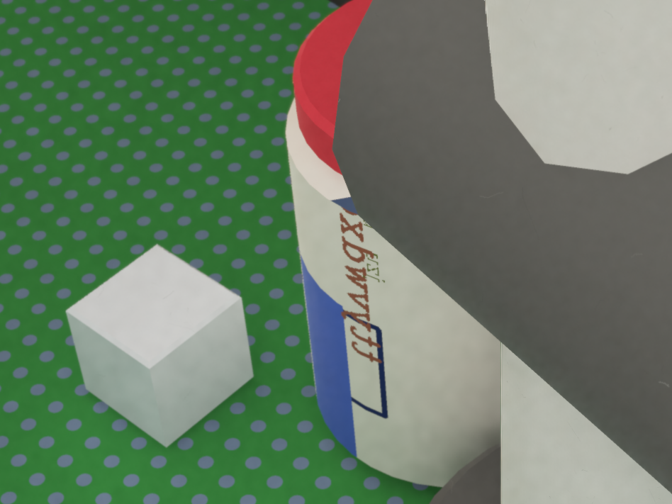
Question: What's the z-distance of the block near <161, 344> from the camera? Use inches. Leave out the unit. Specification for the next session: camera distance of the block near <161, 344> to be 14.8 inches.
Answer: 19

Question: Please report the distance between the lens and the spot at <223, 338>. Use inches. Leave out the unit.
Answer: 19.6

